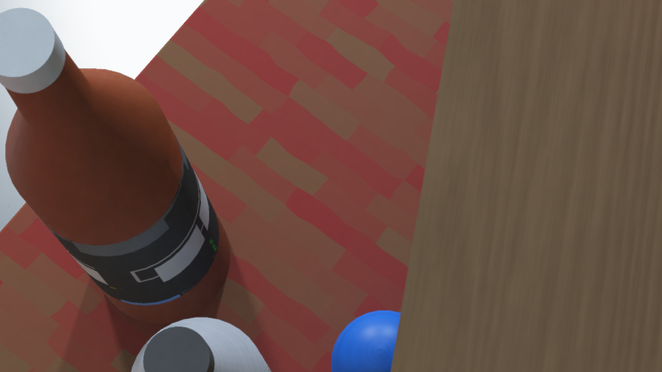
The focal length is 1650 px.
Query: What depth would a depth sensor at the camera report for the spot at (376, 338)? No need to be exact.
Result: about 85 cm
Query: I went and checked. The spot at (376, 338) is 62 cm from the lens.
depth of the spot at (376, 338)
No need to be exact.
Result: 62 cm
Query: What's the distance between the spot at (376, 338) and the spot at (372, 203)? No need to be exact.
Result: about 8 cm
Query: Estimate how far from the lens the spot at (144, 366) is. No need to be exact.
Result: about 53 cm
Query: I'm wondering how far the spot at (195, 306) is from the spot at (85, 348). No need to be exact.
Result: about 5 cm
